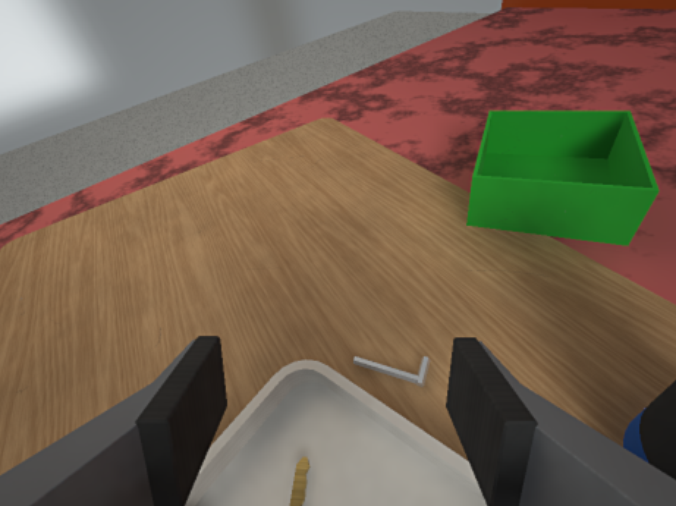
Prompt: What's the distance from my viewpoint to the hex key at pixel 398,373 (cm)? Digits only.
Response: 16.8

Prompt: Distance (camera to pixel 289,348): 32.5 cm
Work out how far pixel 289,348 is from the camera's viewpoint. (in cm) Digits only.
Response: 32.5

